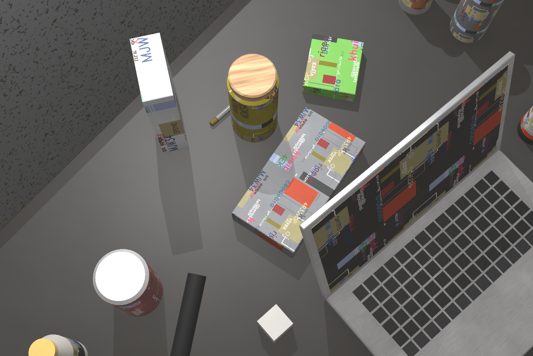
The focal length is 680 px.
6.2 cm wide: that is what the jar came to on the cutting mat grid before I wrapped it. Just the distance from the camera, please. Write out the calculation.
Real size = 6.2 cm (from the question)
Endpoints: (228, 98), (277, 98)
Size in pixels = 277 - 228 = 49 px
Distance from the camera = focal length * real size / size in pixels = 680 * 6.2 / 49 = 86.0 cm
